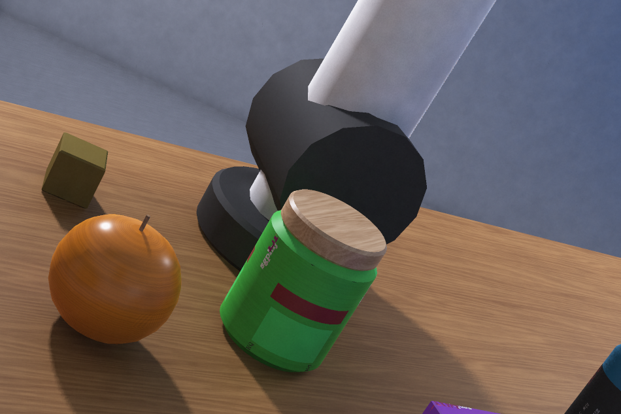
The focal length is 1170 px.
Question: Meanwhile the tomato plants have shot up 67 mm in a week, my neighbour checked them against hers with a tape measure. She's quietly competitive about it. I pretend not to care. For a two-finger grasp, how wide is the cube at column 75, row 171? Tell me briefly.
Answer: Just about 36 mm.

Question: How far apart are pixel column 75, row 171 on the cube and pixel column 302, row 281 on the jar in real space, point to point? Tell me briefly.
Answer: Close to 187 mm.

